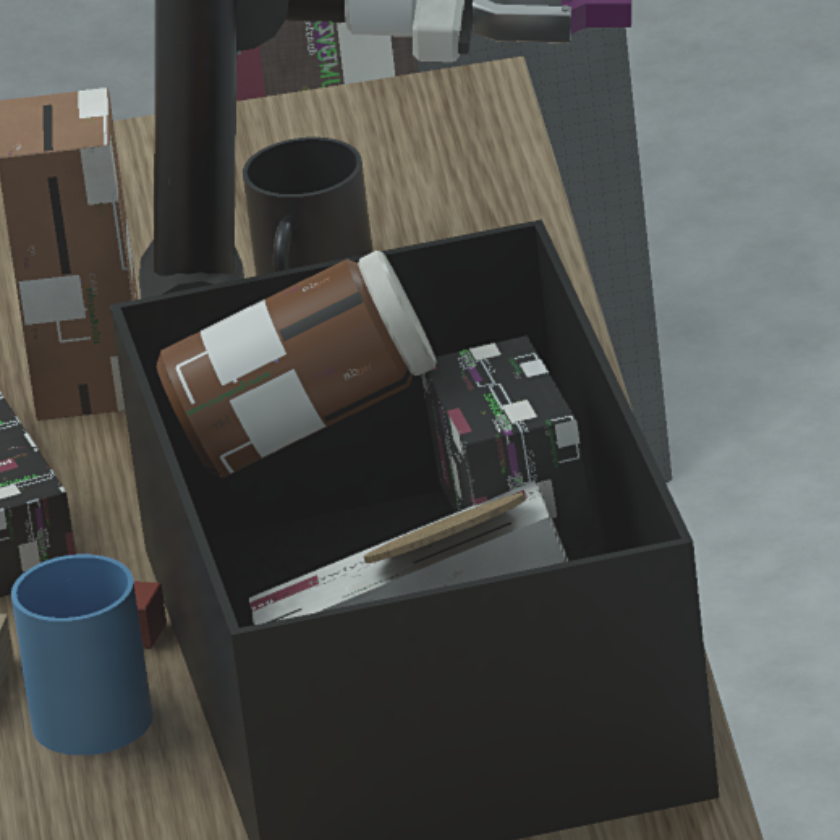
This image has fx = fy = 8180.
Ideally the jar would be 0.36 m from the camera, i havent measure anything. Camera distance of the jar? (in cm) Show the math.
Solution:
True size ≈ 8.1 cm
Endpoints: (264, 299), (326, 426)
Size in the image = sqrt((326 - 264)^2 + (426 - 299)^2) = 141 px
Depth = focal length * true size / size in the image = 8180 * 8.1 / 141 = 469.9 cm
